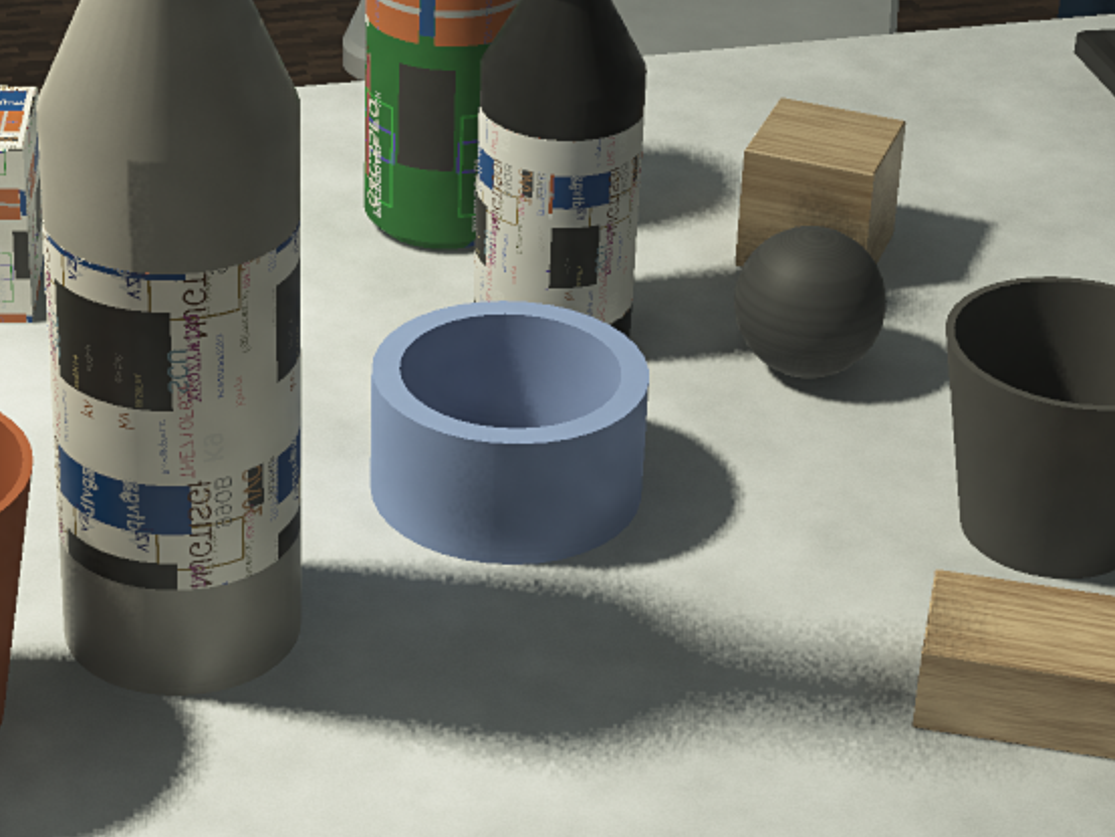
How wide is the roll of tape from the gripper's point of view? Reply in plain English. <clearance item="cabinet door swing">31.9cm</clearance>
Measured across, the roll of tape comes to 9.2cm.
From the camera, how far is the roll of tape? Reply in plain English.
Seen from the camera, the roll of tape lies at a depth of 95.2cm.
